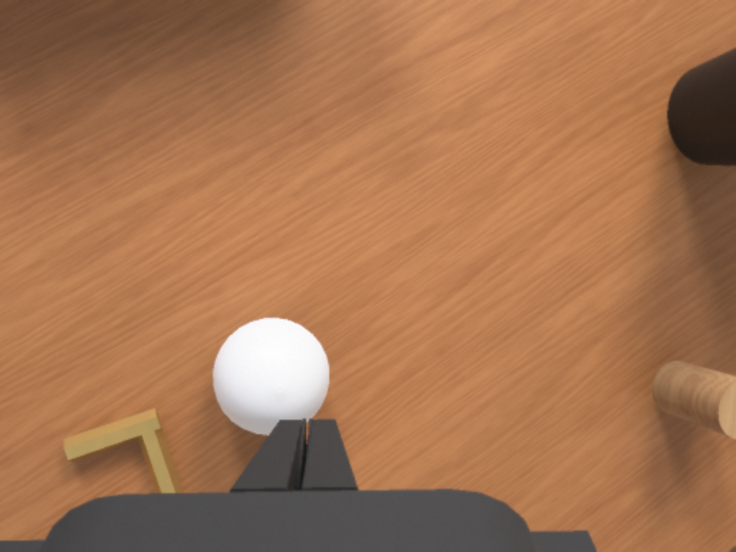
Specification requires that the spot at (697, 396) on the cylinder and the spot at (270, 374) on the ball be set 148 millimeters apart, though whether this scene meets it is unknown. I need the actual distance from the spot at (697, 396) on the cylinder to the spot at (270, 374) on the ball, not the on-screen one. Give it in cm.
18.9 cm
